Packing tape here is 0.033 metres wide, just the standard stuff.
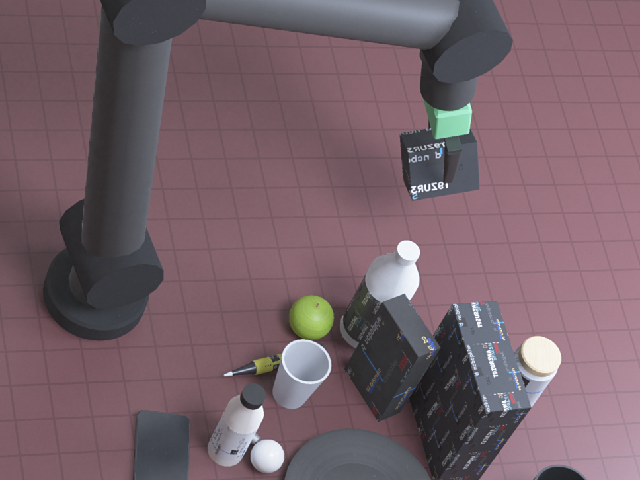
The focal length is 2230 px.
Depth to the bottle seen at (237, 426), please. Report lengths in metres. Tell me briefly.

The bottle seen at (237, 426) sits 2.76 metres from the camera.

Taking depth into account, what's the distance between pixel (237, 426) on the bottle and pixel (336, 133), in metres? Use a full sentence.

In the real scene, pixel (237, 426) on the bottle and pixel (336, 133) are separated by 0.59 metres, point to point.

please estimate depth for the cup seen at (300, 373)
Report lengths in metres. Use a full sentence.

The distance from the camera to the cup seen at (300, 373) is 2.93 metres.

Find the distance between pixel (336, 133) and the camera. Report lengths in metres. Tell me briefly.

Measured from the camera, pixel (336, 133) is 3.19 metres away.

